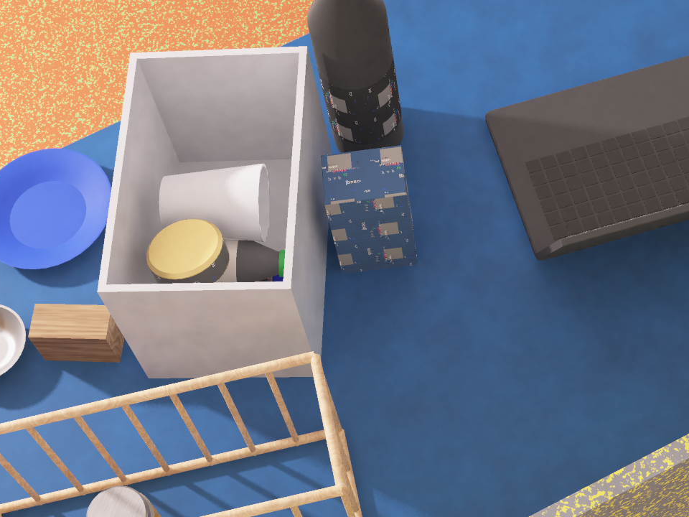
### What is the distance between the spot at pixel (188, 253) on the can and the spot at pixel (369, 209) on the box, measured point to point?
0.2 meters

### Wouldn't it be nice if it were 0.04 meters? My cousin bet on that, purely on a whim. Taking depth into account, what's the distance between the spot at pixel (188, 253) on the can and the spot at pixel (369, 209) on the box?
0.2 meters

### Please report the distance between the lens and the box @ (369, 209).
1.56 meters

